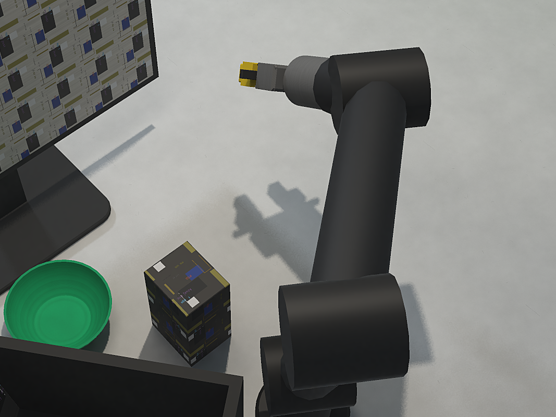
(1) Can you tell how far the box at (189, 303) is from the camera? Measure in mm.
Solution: 1135
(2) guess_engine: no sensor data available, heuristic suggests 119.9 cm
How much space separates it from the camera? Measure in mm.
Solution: 1135
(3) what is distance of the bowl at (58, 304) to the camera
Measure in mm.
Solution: 1273
